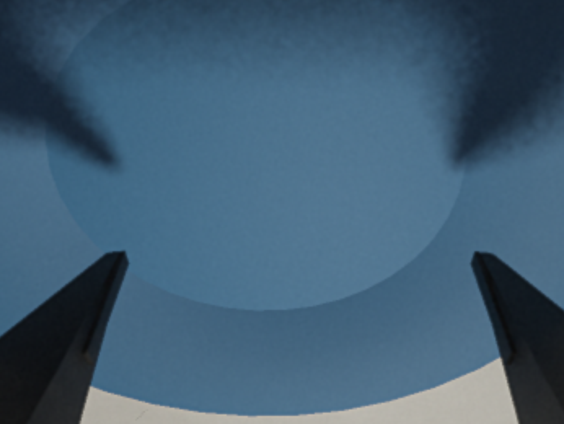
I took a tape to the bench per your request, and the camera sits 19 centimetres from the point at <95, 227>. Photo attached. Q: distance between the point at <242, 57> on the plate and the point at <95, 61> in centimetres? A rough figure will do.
4 centimetres
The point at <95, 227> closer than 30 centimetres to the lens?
yes
